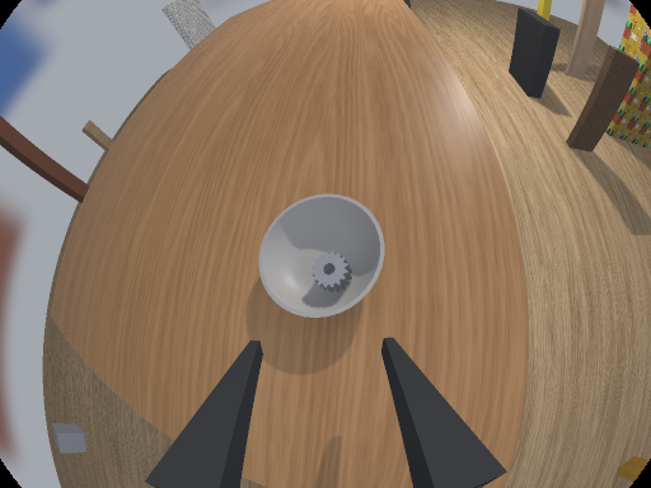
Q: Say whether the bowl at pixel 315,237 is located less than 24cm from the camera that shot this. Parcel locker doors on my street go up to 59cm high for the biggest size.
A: Yes.
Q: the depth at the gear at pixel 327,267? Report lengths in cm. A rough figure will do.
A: 18cm.
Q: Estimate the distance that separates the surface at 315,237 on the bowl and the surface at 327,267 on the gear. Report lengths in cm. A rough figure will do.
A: 4cm.
